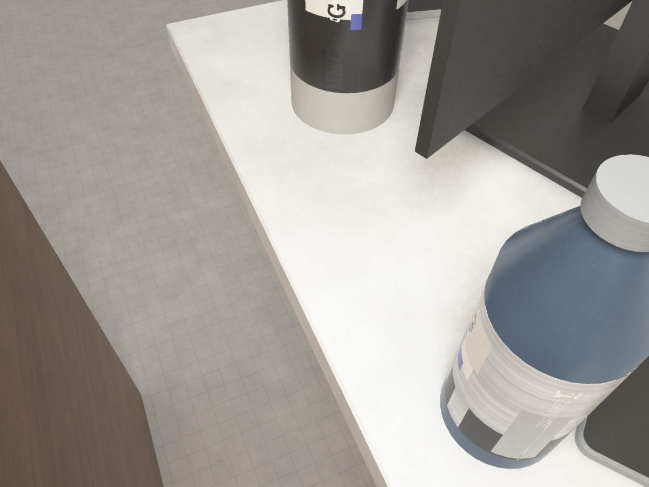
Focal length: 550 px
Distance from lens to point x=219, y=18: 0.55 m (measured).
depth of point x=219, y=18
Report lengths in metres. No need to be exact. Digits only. 0.55
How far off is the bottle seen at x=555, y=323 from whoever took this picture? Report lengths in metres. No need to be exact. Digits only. 0.19
